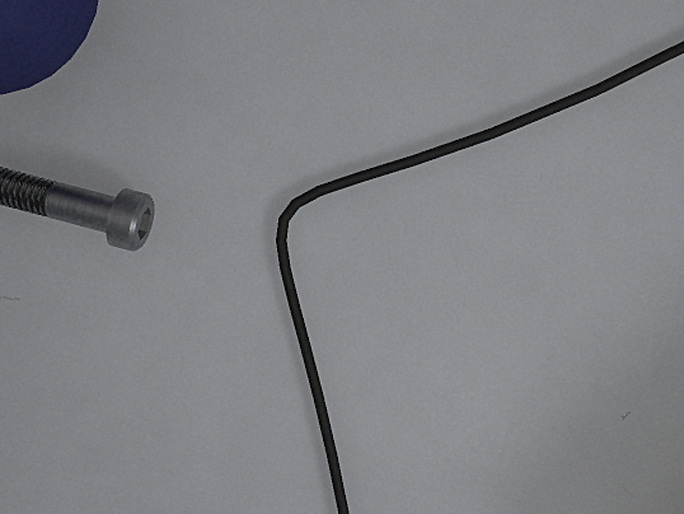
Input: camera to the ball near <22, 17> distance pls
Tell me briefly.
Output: Depth: 18.4 cm.
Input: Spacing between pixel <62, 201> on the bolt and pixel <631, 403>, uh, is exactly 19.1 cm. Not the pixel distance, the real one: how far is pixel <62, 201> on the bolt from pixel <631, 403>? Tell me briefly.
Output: 19.1 cm, as you mentioned.
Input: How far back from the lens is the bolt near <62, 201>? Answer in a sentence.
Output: The camera is 22.4 cm from the bolt near <62, 201>.
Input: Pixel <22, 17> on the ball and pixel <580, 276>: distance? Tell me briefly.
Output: Straight line: 17.7 cm.
